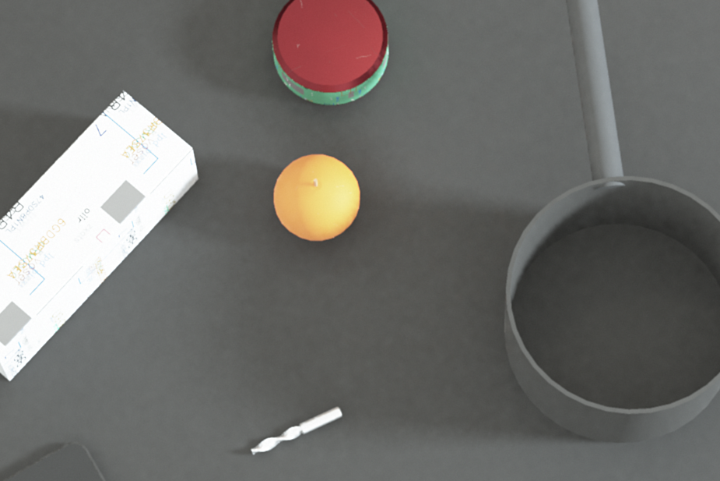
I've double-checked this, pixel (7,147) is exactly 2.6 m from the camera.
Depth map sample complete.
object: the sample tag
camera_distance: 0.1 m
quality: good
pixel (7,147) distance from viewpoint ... 2.6 m
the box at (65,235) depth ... 2.5 m
